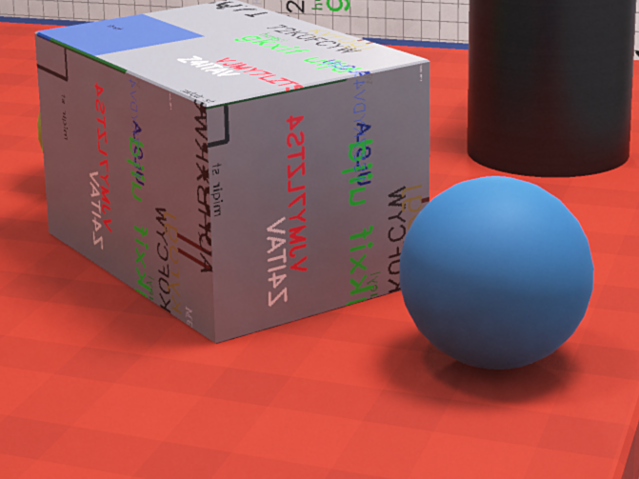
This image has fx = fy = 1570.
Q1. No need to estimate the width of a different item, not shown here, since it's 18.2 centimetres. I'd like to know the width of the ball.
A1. 6.5 centimetres

